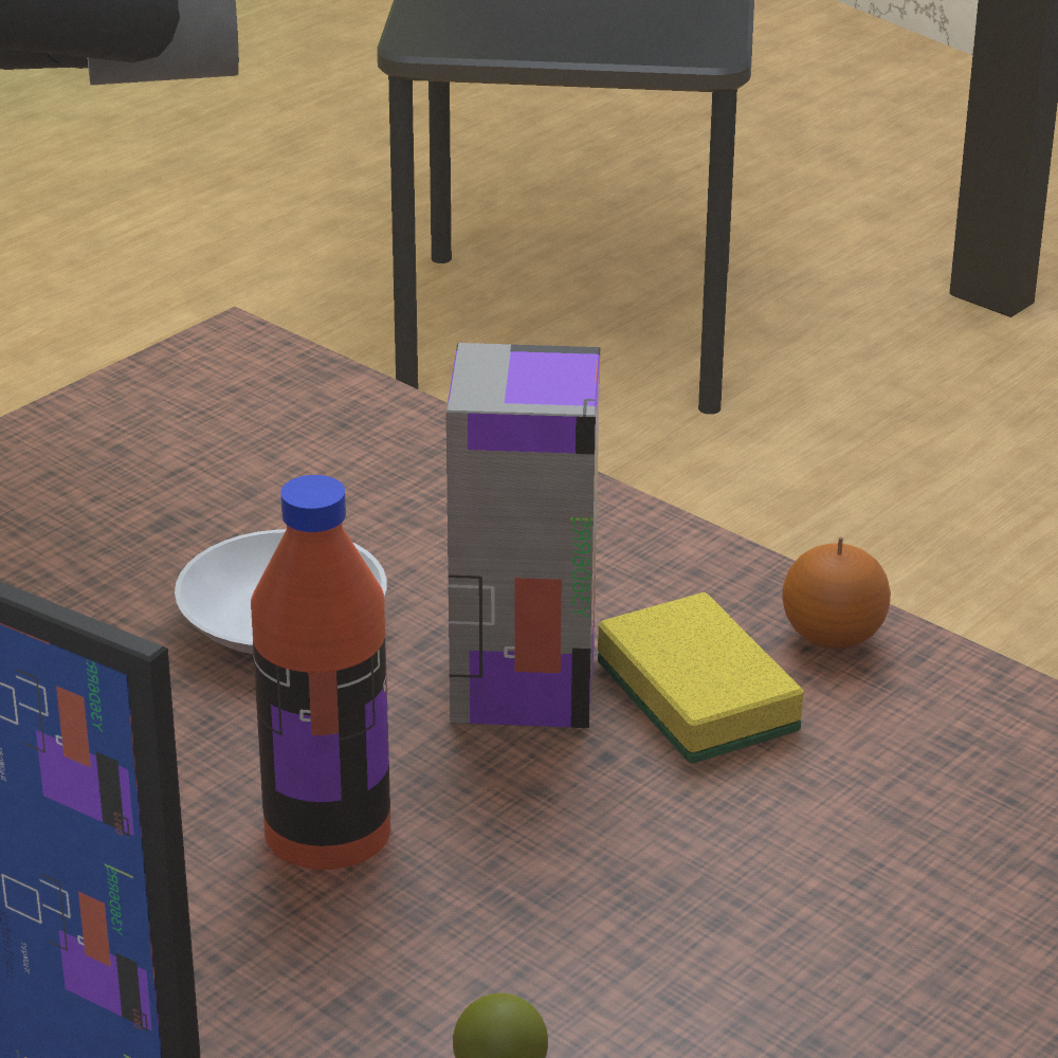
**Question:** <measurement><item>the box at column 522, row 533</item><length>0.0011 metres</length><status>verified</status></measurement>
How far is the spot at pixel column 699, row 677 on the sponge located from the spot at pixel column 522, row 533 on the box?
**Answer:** Approx. 0.13 metres

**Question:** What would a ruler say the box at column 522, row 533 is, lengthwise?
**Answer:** About 0.2 metres, going by the photo. Is 0.0011 metres a typo?

